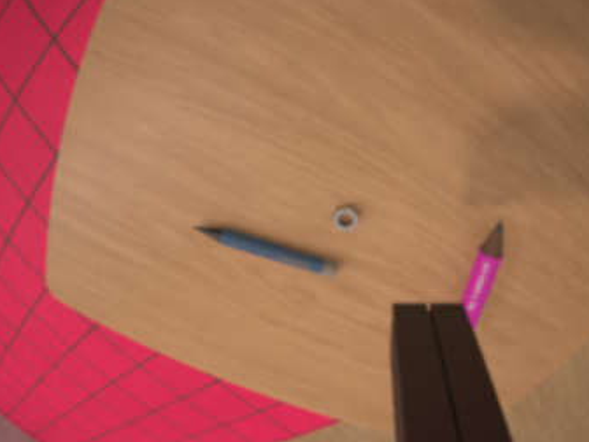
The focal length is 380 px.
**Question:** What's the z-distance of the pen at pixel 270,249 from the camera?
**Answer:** 8 inches

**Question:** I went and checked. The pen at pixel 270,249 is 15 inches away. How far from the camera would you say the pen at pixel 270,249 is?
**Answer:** 15 inches

